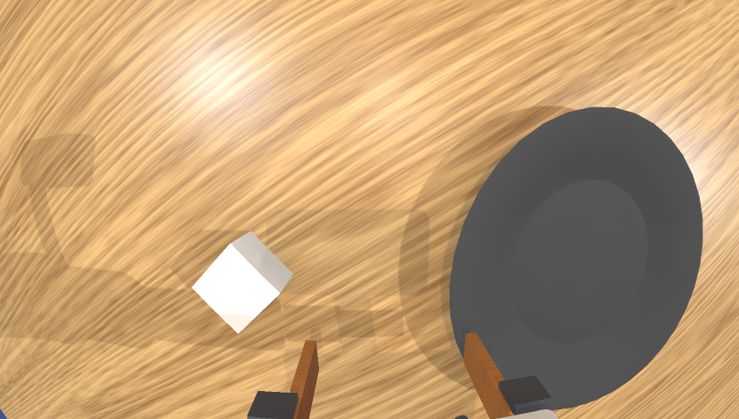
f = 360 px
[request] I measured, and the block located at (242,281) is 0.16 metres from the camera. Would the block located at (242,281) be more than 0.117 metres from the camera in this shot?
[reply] Yes
